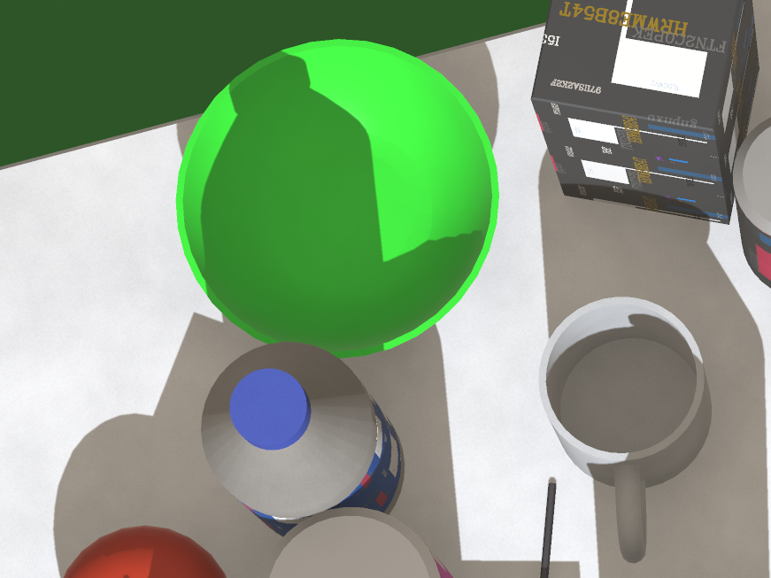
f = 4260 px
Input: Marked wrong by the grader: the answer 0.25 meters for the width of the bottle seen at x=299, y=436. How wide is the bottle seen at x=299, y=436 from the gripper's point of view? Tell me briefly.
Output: The bottle seen at x=299, y=436: about 0.07 meters.
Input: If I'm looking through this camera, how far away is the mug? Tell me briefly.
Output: Maybe 1.8 meters.
